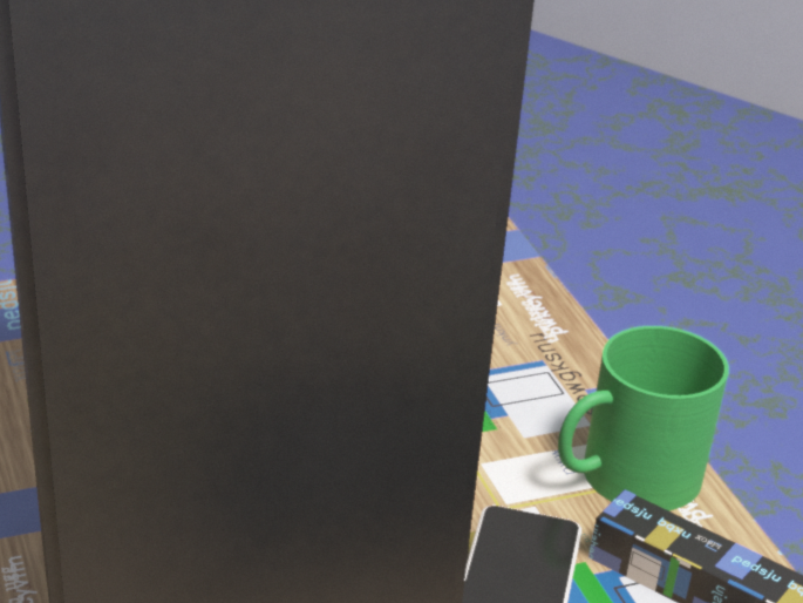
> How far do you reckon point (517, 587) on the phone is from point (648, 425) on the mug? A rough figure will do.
6 inches
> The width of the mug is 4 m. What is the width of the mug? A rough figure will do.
4 m can't be right. It looks like about 4 inches.
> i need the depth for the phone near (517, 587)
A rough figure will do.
43 inches
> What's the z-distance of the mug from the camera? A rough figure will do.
44 inches
